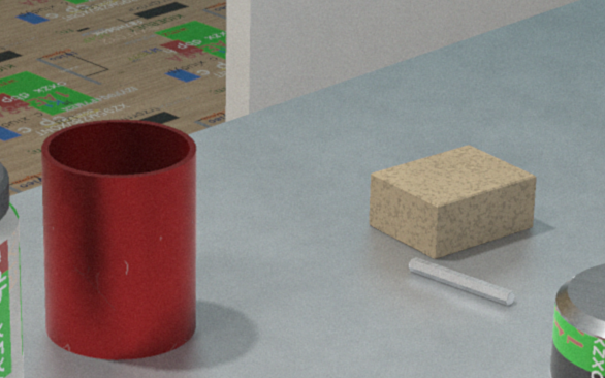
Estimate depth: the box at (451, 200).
1169 millimeters
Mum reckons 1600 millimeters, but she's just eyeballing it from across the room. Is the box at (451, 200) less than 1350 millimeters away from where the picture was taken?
yes
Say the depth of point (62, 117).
3868 millimeters
